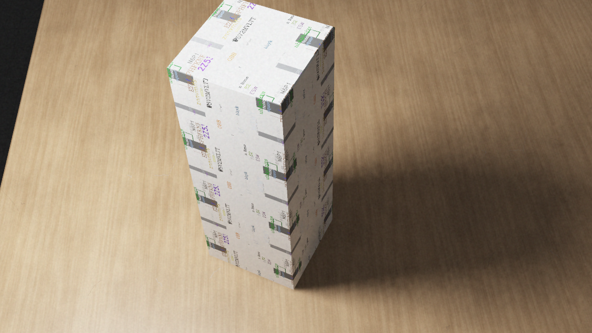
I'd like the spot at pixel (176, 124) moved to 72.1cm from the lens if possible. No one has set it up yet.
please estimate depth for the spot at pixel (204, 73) 39.8cm
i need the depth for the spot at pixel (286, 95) 38.6cm
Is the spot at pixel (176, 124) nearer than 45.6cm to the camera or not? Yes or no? no
